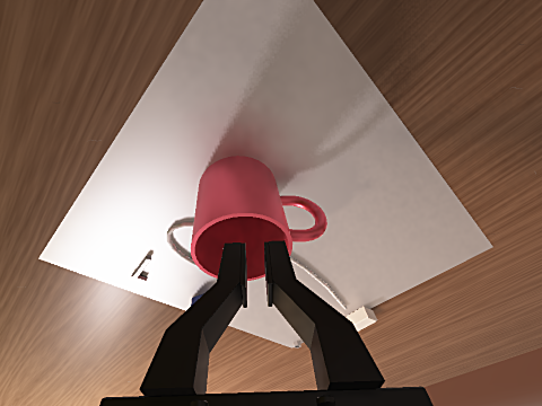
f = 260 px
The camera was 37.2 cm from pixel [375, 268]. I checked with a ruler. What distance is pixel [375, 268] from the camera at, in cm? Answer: 37.2 cm
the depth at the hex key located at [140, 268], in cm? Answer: About 29.7 cm
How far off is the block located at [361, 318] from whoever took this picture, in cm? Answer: About 42.5 cm
